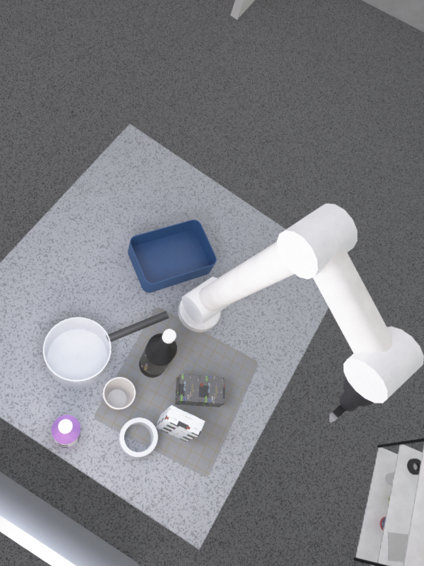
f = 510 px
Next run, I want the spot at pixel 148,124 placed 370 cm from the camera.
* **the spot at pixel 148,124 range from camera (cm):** 279.3
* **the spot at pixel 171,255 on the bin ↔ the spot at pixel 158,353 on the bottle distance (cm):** 42.6
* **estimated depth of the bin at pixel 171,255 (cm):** 157.1
